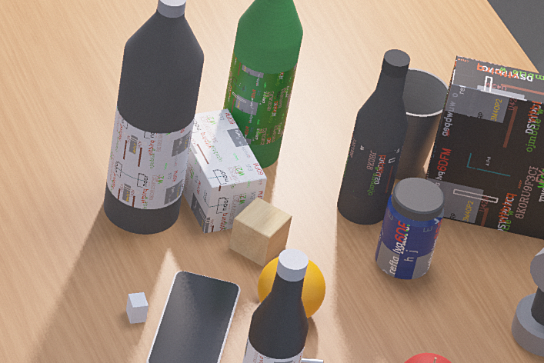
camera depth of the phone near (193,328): 2.62 m
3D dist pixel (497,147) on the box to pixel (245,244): 0.31 m
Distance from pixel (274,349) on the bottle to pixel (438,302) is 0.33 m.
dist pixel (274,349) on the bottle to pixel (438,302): 0.33 m
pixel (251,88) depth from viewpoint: 2.74 m
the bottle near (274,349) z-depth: 2.43 m
